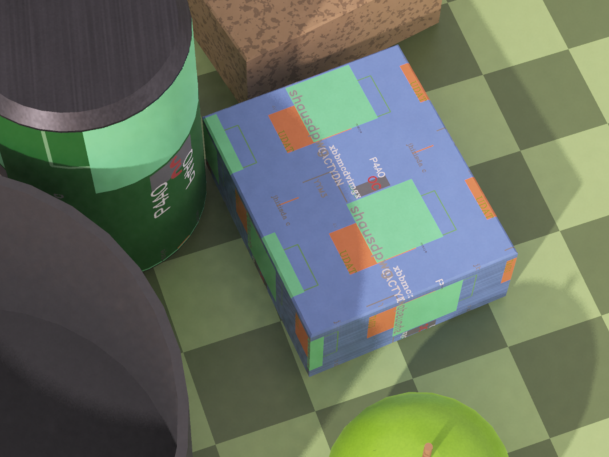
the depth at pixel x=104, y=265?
48.2 cm

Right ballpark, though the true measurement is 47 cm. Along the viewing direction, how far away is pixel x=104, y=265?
47 cm

